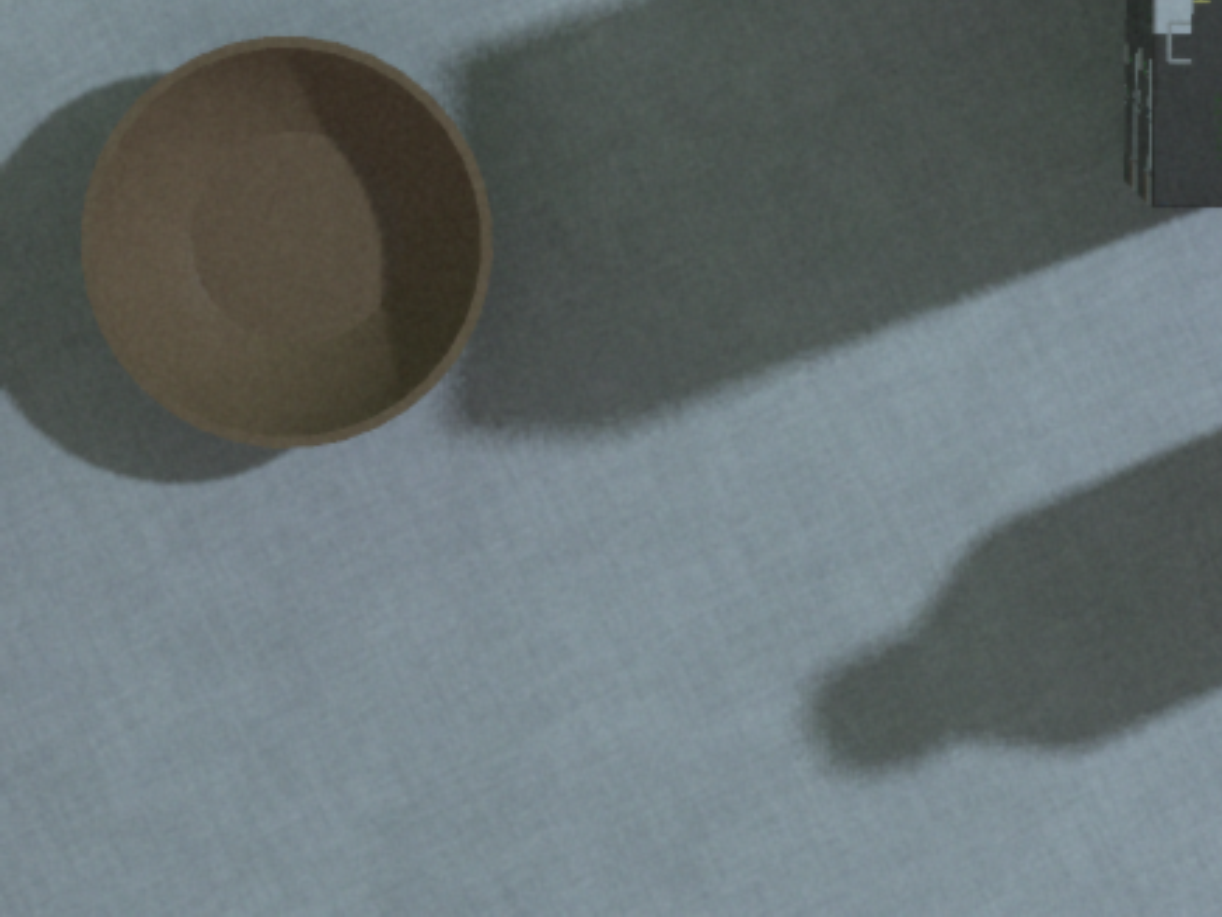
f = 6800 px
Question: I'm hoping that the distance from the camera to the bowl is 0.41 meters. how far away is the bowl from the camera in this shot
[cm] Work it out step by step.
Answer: Physical span: about 10.7 cm
Endpoints: (82, 242), (491, 242)
Apparent span = 491 - 82 = 409 px
Distance from the camera = focal length * physical span / apparent span = 6800 * 10.7 / 409 = 177.9 cm
